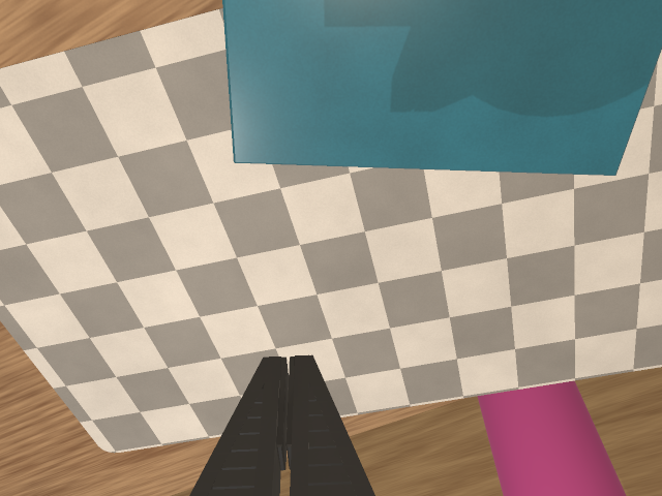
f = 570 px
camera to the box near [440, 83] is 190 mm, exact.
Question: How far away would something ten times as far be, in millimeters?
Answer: 1900 mm

